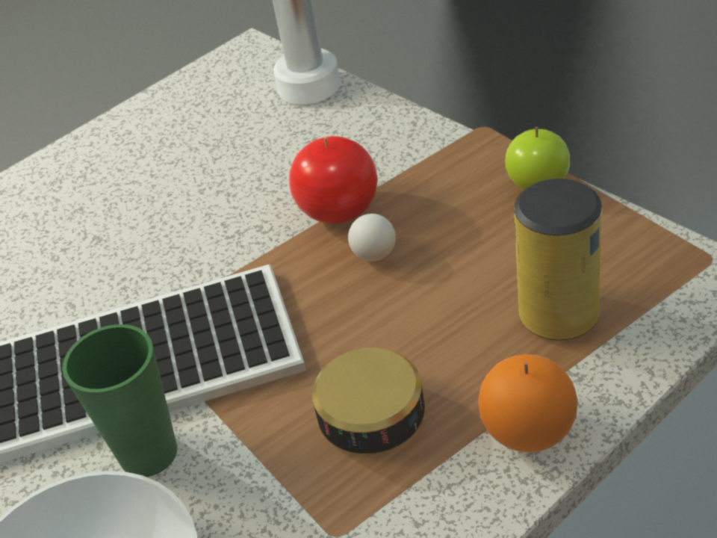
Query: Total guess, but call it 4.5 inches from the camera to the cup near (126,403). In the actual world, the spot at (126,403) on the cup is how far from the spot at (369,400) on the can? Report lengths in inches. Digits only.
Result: 7.1
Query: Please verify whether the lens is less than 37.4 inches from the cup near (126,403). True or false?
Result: True
